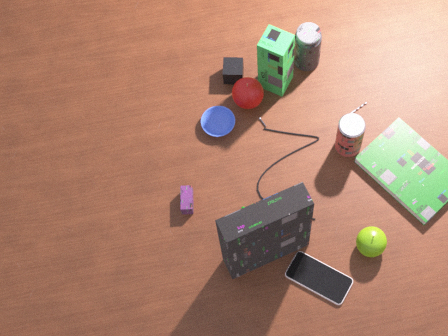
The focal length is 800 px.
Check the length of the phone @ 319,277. 0.15 metres
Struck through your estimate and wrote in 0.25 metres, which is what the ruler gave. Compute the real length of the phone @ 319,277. 0.25 metres
